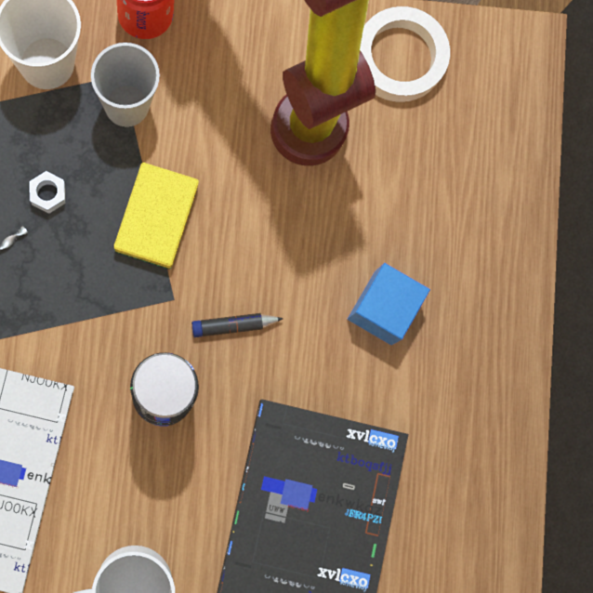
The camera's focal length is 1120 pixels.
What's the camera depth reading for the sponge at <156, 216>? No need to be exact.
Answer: 127 centimetres.
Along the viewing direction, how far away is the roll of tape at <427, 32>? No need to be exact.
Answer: 131 centimetres.
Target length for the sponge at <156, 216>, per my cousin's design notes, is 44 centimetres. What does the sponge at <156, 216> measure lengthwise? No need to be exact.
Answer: 11 centimetres.
